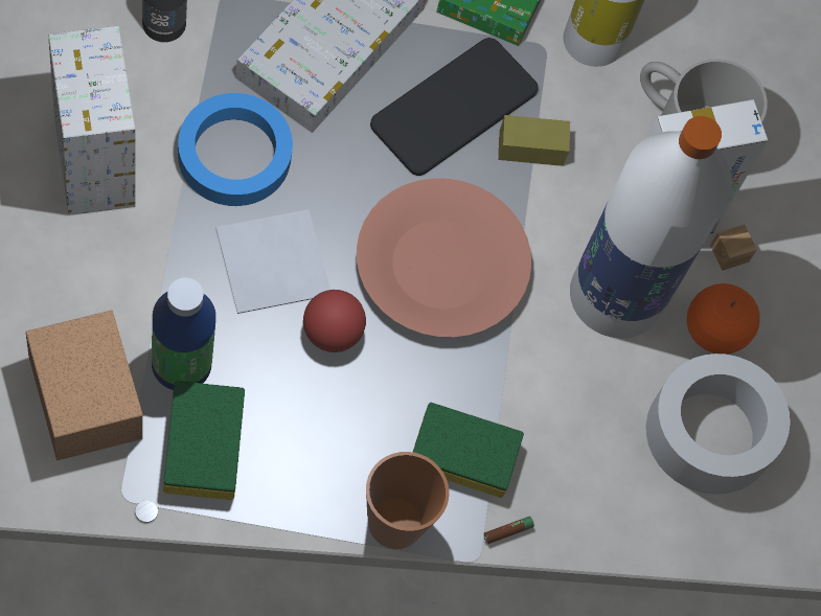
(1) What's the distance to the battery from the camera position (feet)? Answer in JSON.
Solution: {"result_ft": 6}
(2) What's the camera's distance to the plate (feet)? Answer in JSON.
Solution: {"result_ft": 6.3}
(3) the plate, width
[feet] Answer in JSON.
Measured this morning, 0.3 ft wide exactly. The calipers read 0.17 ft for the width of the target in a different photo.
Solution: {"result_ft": 0.3}
